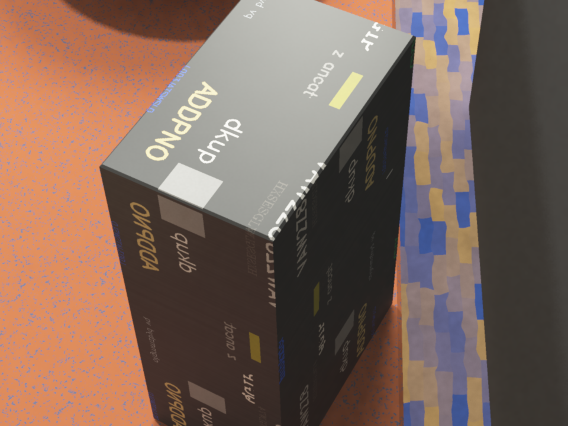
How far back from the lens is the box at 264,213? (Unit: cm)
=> about 35.7 cm
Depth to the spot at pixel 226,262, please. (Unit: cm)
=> about 37.3 cm
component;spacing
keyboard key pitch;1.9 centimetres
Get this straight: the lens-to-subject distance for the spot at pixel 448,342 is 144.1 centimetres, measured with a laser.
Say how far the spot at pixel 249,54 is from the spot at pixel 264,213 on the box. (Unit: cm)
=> about 6.7 cm
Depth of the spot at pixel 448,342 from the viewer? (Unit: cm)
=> 144.1 cm
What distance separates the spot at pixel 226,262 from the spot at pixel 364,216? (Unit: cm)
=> about 7.5 cm
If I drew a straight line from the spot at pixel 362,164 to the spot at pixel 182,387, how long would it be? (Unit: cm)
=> about 11.8 cm
